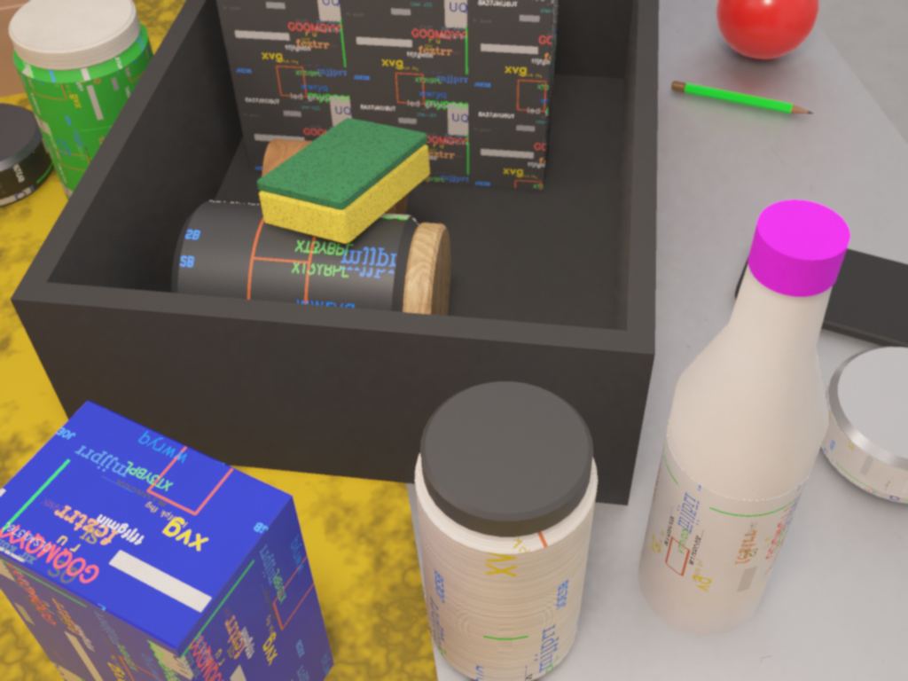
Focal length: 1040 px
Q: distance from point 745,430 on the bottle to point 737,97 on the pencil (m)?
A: 0.455 m
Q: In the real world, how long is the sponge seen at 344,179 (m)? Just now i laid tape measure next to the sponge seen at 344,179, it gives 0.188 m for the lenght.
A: 0.188 m
